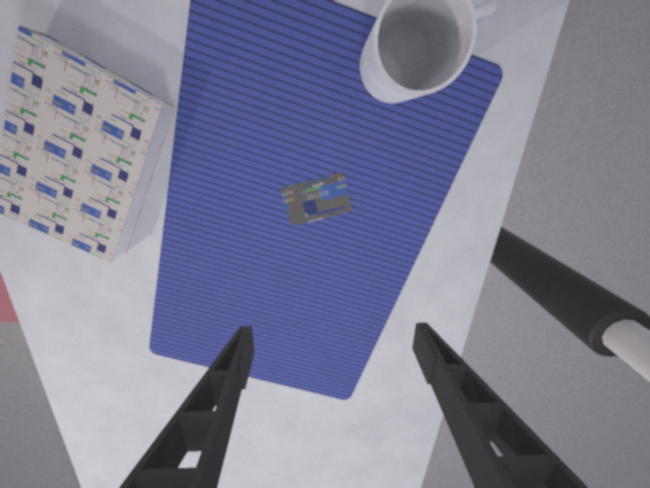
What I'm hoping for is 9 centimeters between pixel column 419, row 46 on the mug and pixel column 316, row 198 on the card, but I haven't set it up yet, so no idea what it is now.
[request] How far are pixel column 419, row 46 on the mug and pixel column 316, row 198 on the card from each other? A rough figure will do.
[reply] 21 centimeters
